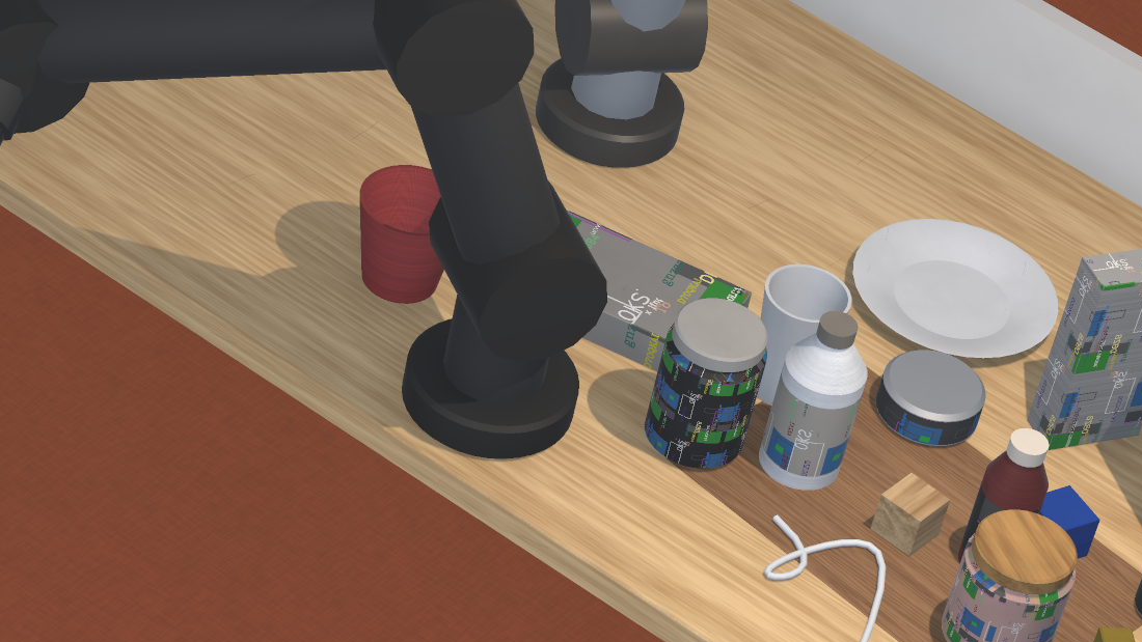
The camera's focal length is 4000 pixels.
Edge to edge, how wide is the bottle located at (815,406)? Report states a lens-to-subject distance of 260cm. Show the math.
Depth = 260.0 cm (your figure)
Edges: (776, 388), (856, 411)
Size in the image = √((856 − 776)² + (411 − 388)²) = 83 px
Real size = depth × size in the image ÷ focal length = 260.0 × 83 ÷ 4000 = 5.4 cm
